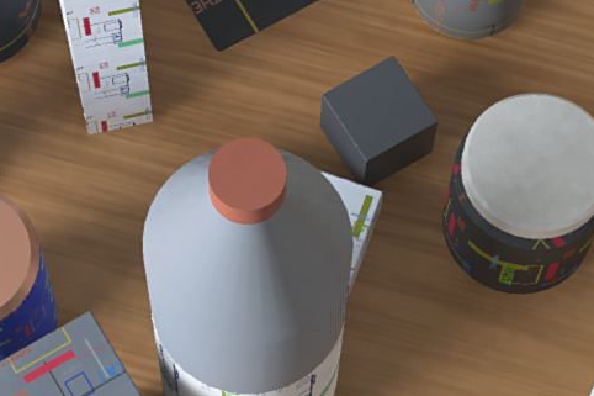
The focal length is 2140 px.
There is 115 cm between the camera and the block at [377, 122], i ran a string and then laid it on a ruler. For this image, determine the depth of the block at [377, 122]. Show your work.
Depth = 115.0 cm (your figure)
Answer: 115.0 cm
